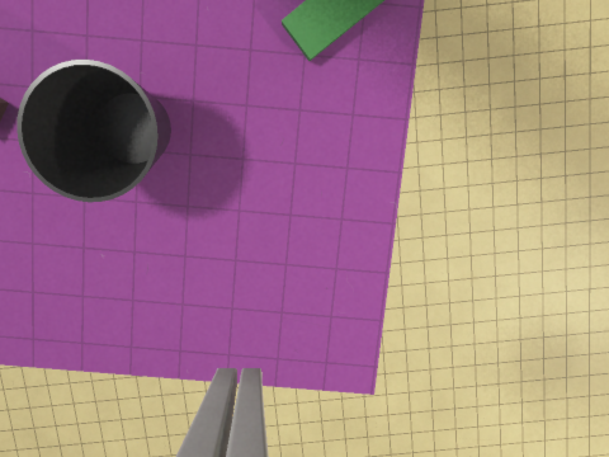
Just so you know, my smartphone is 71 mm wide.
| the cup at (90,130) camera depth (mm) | 456 |
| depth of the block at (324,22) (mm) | 443 |
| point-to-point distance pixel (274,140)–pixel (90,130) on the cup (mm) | 152 |
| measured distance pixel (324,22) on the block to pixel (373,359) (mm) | 299 |
